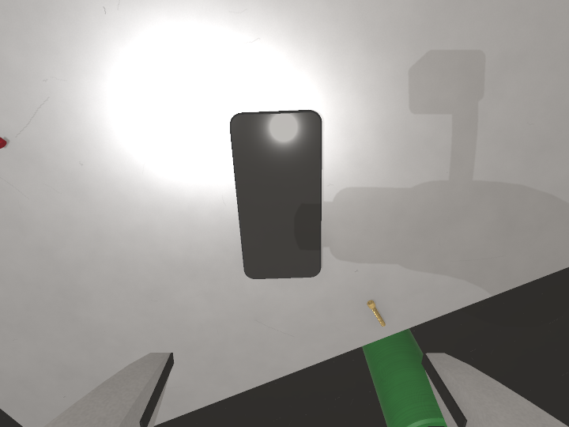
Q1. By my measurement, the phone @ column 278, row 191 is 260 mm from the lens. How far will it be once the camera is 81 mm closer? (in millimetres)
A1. 179 mm

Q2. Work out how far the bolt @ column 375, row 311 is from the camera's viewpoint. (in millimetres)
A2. 309 mm

